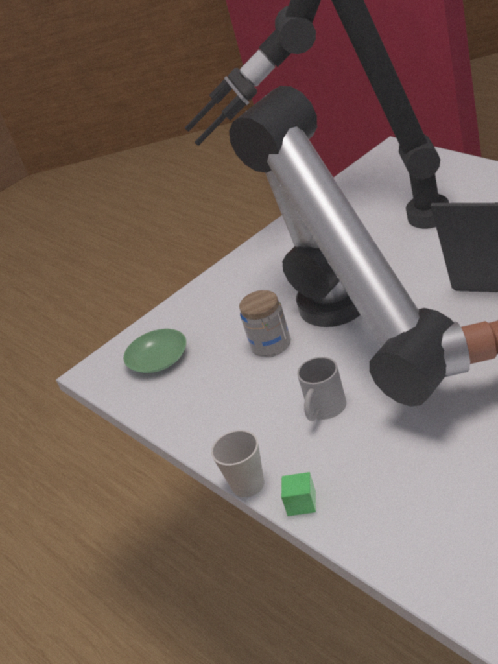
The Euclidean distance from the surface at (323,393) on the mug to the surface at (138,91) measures 9.4 feet.
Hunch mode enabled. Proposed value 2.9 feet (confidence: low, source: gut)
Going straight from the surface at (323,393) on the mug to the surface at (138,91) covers 9.4 feet.
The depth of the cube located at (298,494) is 4.7 feet.
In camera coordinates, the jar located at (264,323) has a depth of 5.7 feet.
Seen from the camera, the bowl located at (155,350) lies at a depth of 6.2 feet.
